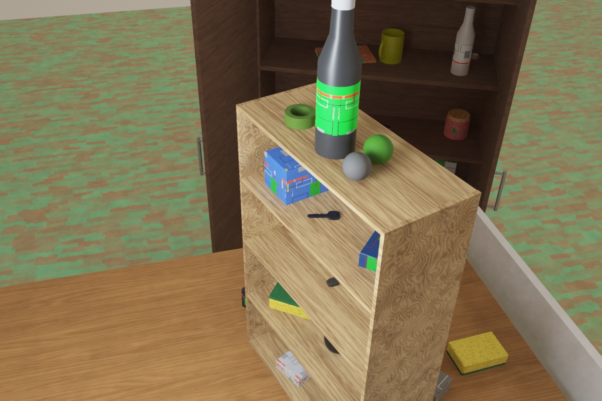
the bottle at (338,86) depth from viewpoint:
84.2 cm
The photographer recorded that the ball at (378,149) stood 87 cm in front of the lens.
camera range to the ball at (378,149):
87 cm
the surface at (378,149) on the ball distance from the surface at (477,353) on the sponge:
65.4 cm
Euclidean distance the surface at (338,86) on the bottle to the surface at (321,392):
68.9 cm
